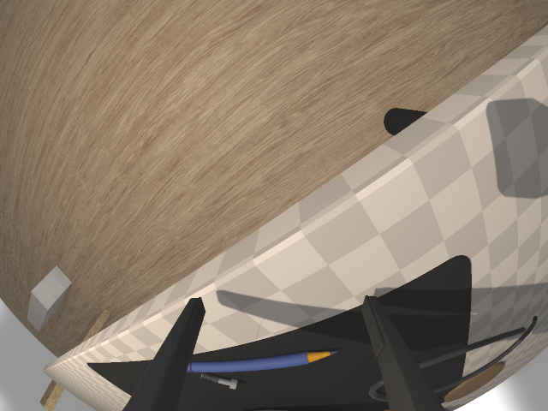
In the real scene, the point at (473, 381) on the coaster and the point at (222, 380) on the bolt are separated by 282 millimeters, point to point.
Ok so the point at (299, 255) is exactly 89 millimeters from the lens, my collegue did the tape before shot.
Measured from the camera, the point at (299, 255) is 89 millimeters away.
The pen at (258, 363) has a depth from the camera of 116 millimeters.
